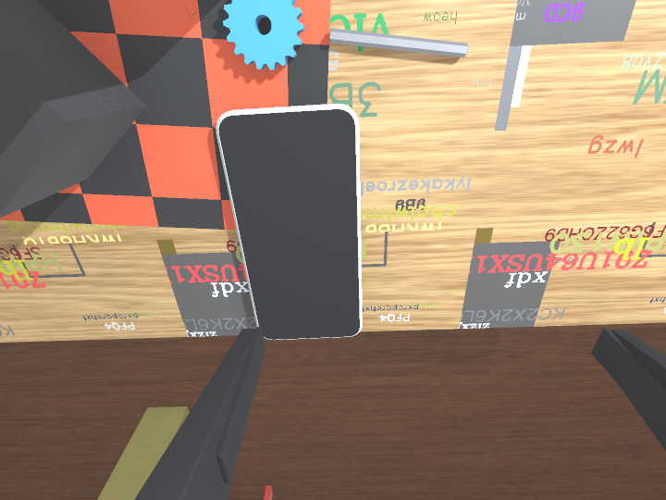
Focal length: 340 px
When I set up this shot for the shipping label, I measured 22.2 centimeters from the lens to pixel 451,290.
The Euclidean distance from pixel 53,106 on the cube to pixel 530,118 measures 20.6 centimeters.
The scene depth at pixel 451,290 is 22.2 centimeters.
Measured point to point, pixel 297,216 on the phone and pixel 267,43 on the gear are 8.3 centimeters apart.
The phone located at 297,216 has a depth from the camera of 18.8 centimeters.
